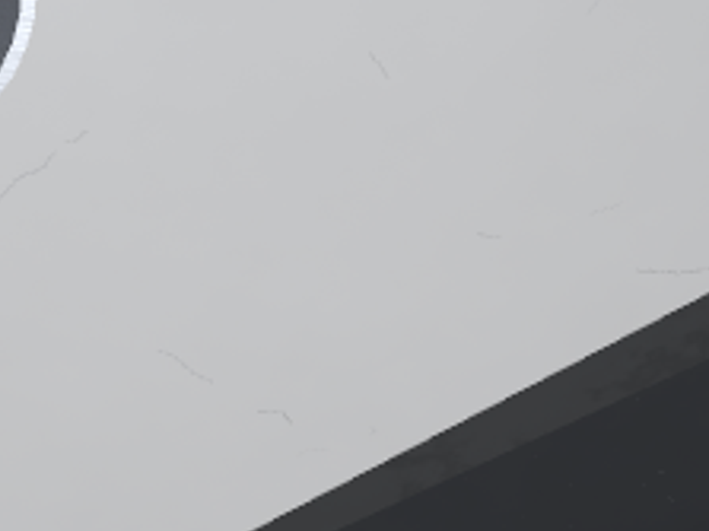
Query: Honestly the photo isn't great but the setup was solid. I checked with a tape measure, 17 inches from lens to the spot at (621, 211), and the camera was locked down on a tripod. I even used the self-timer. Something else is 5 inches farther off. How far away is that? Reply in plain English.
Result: It works out to 22 inches.
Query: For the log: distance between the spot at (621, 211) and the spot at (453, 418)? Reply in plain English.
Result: It comes to 3 inches.
